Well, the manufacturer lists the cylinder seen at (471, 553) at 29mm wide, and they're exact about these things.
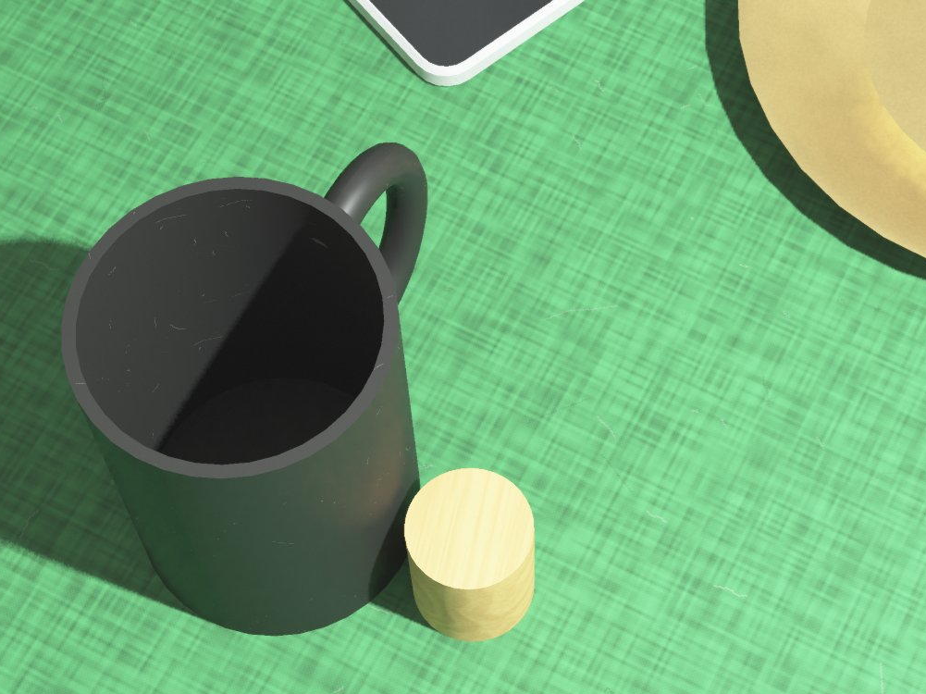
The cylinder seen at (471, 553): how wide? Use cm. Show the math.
Physical span ≈ 2.9 cm, as given
There's nothing to calculate: the width is 2.9 cm.
